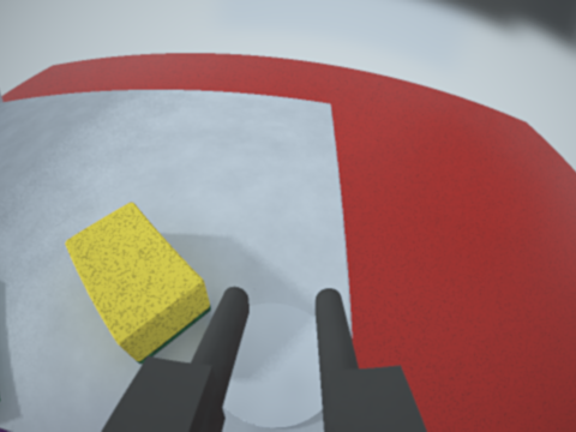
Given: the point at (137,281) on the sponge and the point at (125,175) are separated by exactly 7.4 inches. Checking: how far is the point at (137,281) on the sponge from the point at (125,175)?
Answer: 7.4 inches.
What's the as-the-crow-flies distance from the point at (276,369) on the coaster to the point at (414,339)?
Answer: 41.8 inches.
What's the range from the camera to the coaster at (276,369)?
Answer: 6.9 inches.
